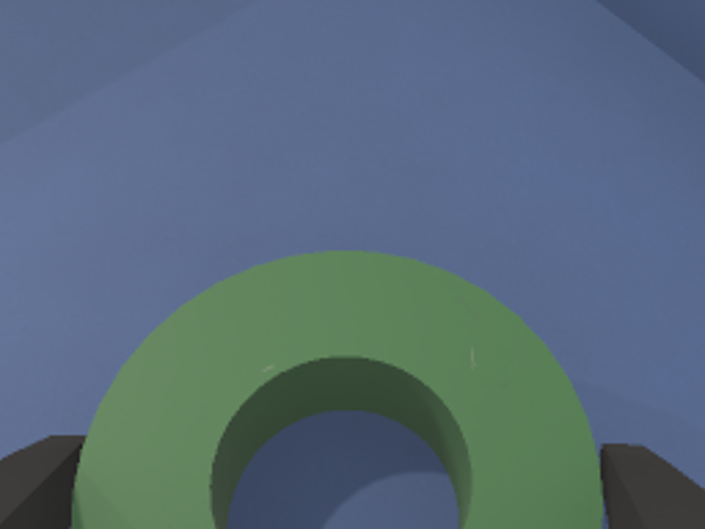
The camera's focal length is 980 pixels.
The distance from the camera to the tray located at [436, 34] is 18.4 centimeters.
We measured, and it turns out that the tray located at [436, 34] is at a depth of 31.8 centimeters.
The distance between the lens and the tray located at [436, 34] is 31.8 centimeters.
